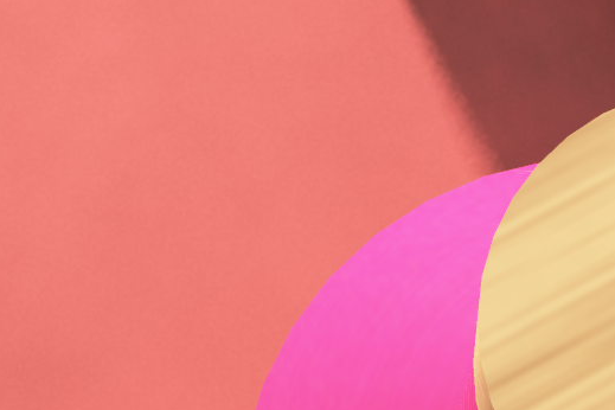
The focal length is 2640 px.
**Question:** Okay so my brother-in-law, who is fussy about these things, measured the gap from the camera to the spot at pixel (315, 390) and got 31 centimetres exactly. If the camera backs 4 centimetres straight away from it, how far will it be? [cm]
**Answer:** 35 centimetres

